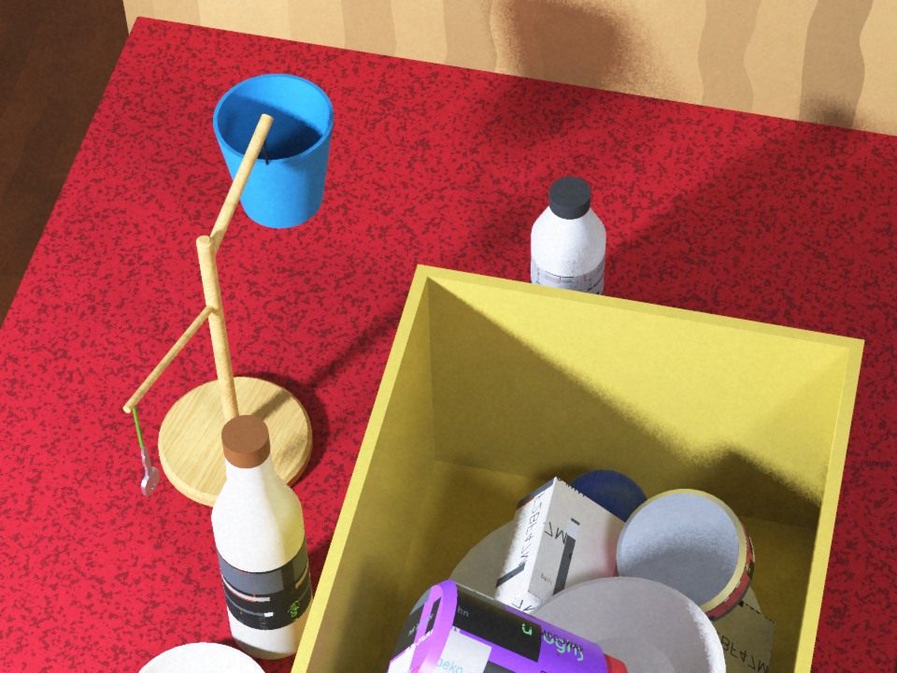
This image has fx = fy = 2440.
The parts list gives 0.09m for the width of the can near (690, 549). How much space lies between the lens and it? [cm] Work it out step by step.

Real span = 9.0 cm (given)
Edges: (629, 517), (751, 579)
Span in the image = √((751 - 629)² + (579 - 517)²) = 137 px
Distance from the camera = focal length × real span / span in the image = 2440 × 9.0 / 137 = 160.3 cm
